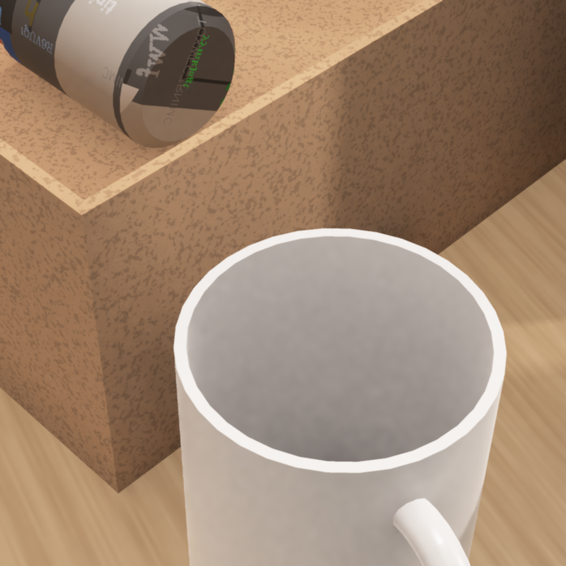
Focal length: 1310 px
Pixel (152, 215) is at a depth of 14 inches.
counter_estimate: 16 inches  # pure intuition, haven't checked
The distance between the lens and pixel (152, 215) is 14 inches.
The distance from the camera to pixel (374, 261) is 14 inches.
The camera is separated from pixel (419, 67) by 17 inches.
